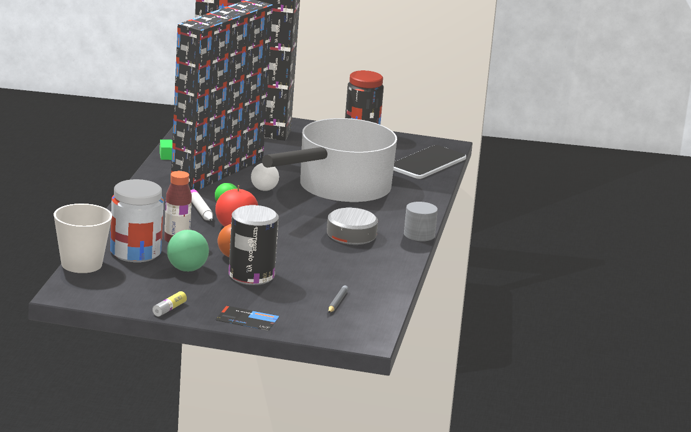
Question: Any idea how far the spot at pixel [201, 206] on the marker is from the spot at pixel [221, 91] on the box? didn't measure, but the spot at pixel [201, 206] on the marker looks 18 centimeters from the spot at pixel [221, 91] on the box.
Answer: 22 centimeters

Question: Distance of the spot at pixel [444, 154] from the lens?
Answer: 365 centimeters

